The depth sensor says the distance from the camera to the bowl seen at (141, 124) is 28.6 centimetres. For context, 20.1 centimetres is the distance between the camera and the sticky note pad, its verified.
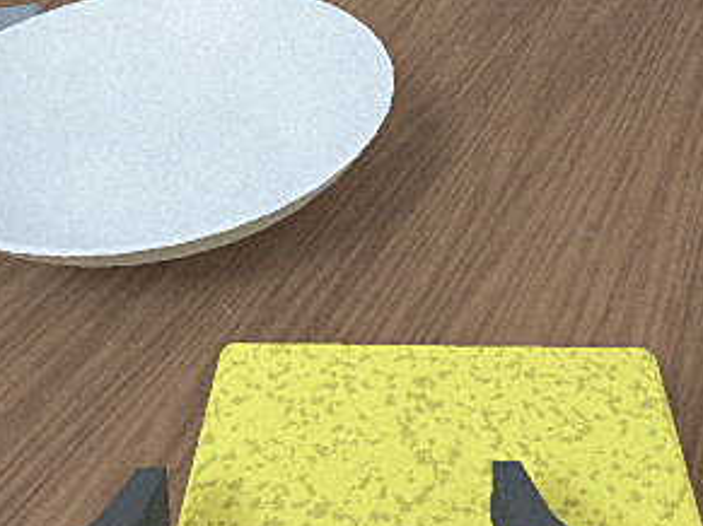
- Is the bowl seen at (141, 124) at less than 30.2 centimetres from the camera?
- yes
